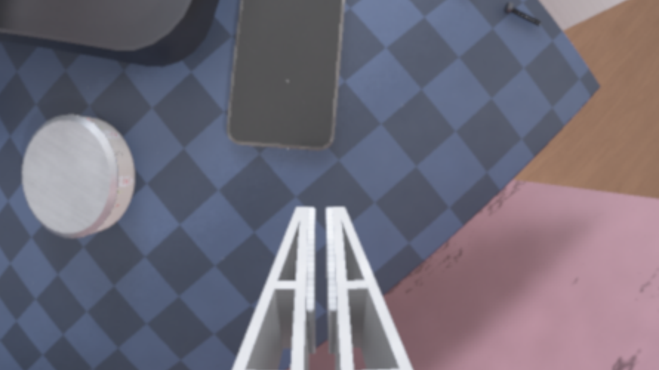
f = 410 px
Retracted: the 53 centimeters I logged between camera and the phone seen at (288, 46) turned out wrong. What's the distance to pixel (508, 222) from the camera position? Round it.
54 centimeters
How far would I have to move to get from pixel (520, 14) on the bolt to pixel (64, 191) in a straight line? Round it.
35 centimeters
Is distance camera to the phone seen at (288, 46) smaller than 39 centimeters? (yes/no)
Yes
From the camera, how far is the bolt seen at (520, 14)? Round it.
27 centimeters
